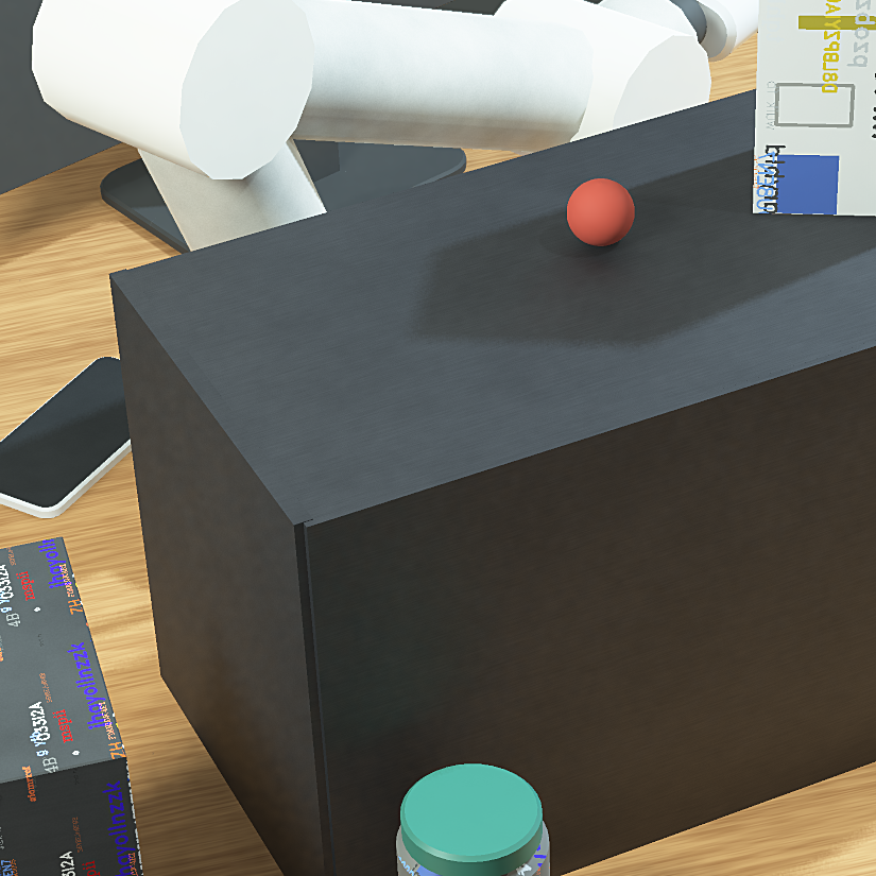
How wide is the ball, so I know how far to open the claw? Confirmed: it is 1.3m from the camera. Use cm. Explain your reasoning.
Depth = 130.0 cm (given)
Endpoints: (567, 212), (633, 212)
Apparent size = 633 − 567 = 66 px
Focal length ≈ 2790 px
True size = depth × apparent size / focal length = 130.0 × 66 / 2790 = 3.1 cm
